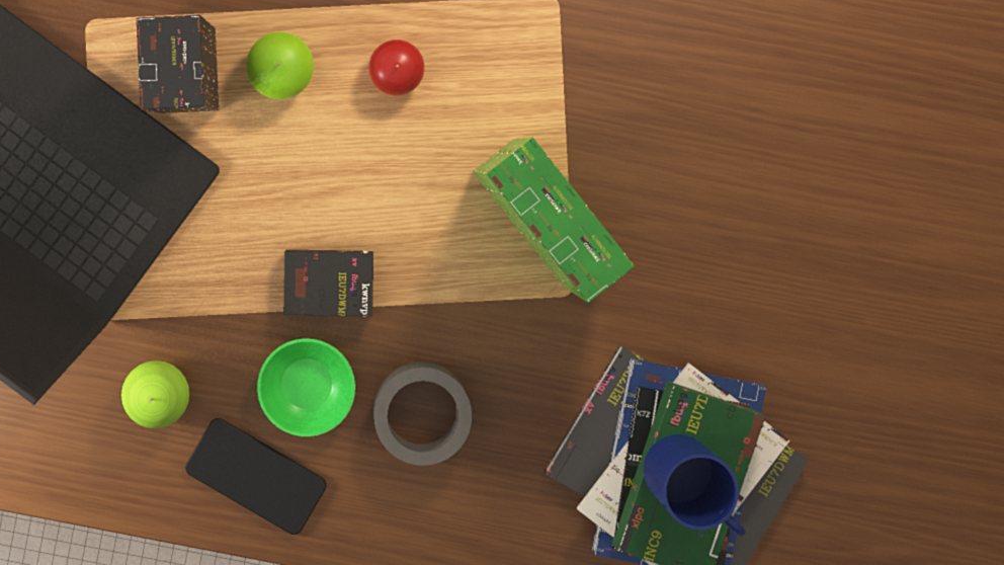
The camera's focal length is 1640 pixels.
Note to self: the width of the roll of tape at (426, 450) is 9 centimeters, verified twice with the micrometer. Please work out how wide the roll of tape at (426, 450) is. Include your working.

Real size ≈ 9.0 cm (your figure)
No estimate is needed, so the answer is 9.0 cm.
